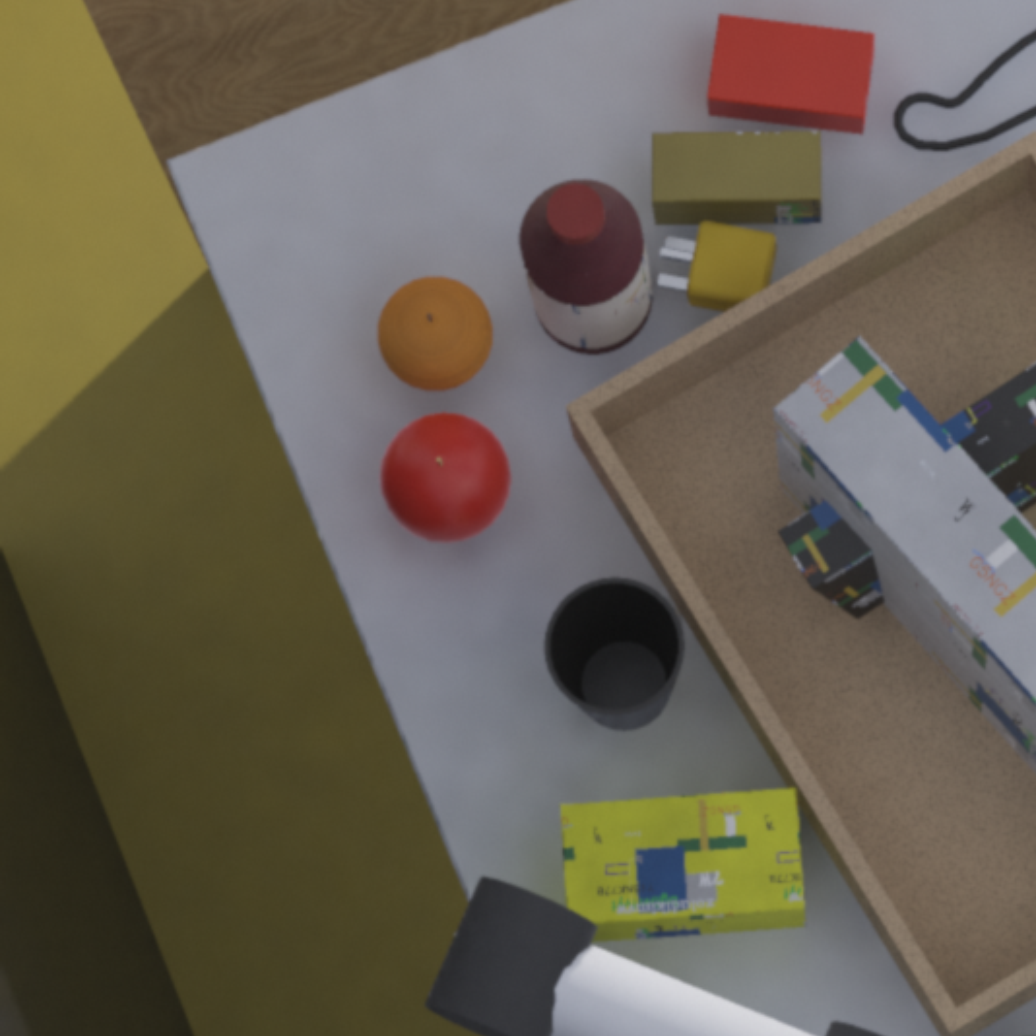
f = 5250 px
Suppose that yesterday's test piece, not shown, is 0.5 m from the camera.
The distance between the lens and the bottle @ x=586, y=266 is 2.8 m.
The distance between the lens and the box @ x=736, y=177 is 2.9 m.
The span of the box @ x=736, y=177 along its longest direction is 0.1 m.
